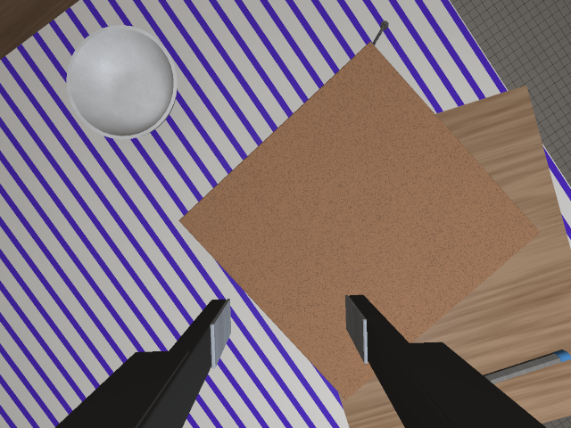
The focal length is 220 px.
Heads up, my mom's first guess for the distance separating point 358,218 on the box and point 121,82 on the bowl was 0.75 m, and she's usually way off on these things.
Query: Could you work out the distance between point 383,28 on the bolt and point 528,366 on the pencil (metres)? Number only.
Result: 0.35
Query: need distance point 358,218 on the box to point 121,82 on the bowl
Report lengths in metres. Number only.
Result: 0.25
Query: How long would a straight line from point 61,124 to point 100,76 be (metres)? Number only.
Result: 0.06
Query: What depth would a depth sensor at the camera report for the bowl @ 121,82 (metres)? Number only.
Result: 0.21
